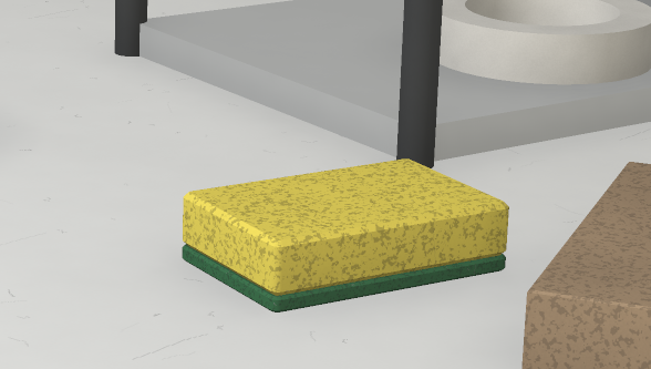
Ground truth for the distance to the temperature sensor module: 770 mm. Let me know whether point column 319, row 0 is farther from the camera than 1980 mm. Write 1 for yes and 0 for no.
0
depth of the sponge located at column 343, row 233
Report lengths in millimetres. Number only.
830
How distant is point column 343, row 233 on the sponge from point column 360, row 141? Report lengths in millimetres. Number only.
211
